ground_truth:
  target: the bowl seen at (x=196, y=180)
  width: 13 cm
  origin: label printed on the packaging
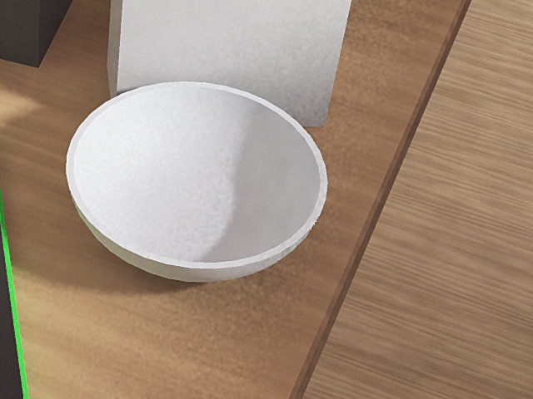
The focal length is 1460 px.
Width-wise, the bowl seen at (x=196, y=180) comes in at 13 cm.
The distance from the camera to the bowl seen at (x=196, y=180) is 77.5 cm.
